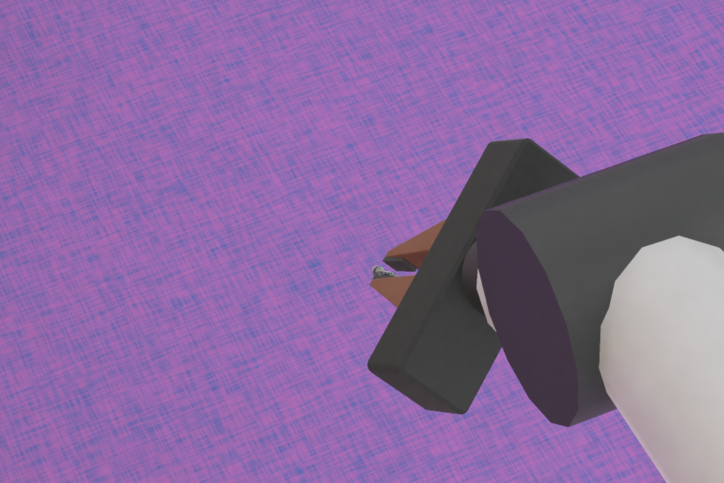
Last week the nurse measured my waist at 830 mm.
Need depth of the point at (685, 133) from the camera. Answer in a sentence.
I'd say 2383 mm.
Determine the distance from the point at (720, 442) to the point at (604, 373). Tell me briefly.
approx 93 mm
